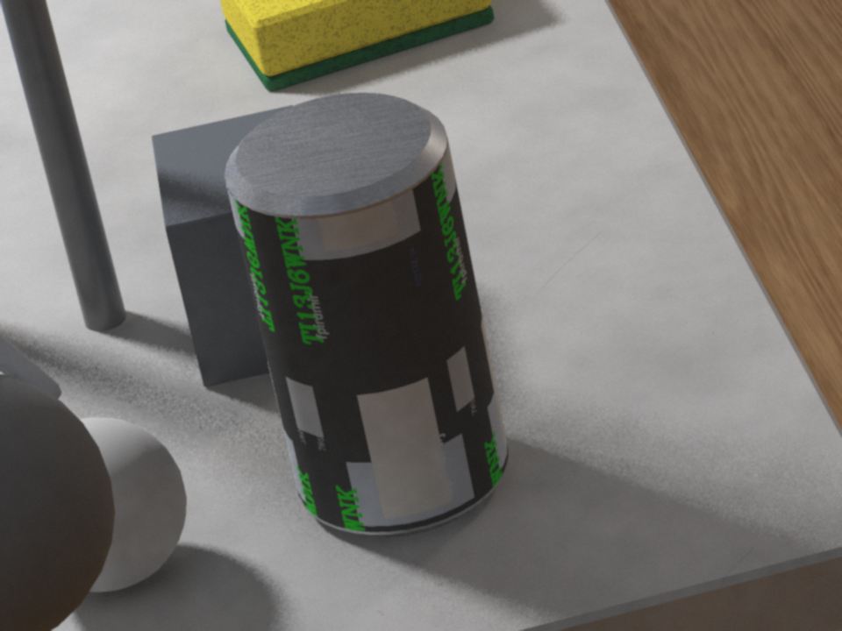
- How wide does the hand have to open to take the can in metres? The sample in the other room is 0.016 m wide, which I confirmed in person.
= 0.06
